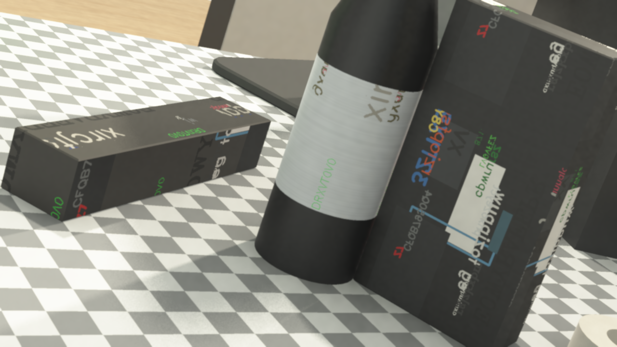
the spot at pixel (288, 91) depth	0.912 m
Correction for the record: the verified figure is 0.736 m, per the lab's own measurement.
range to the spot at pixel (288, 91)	0.736 m
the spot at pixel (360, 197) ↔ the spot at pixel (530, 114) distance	0.081 m
